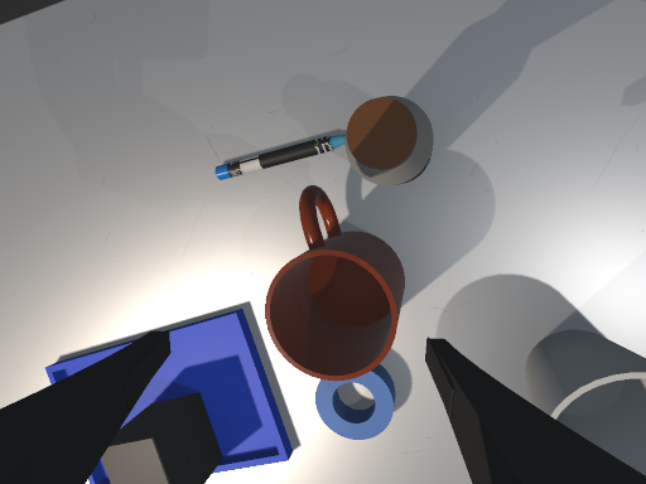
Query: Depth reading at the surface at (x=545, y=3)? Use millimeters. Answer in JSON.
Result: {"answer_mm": 261}
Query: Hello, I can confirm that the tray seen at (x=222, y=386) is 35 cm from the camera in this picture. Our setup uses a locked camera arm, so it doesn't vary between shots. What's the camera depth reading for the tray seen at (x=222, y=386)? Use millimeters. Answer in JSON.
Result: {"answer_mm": 350}
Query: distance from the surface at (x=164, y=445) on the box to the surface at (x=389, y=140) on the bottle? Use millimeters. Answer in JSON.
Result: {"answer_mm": 266}
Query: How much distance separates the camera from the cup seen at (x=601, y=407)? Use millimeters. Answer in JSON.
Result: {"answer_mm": 282}
